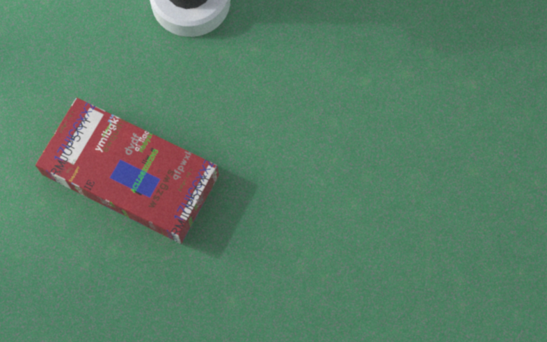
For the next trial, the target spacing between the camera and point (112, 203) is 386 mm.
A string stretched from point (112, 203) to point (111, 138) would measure 71 mm.
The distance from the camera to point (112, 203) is 1029 mm.
